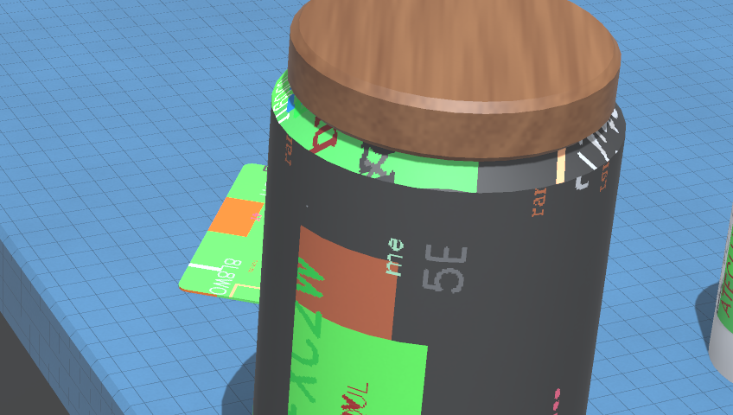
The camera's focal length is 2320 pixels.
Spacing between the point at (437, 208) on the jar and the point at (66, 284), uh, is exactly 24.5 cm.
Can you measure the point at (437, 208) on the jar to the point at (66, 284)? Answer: 24.5 cm.
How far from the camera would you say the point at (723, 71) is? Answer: Around 104.8 cm.
